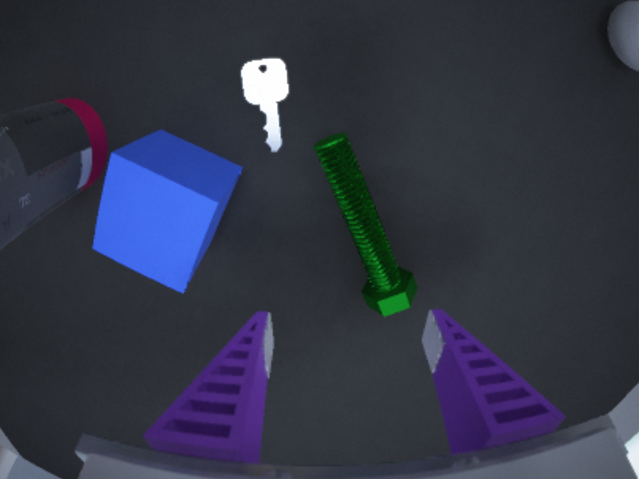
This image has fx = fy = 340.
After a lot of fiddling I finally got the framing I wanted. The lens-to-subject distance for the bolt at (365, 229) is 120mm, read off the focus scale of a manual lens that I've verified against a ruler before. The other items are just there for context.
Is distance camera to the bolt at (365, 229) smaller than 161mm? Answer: Yep
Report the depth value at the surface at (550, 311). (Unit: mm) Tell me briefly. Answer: The distance from the camera to the surface at (550, 311) is 162mm.
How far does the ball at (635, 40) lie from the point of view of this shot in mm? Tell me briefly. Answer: Seen from the camera, the ball at (635, 40) lies at a depth of 74mm.
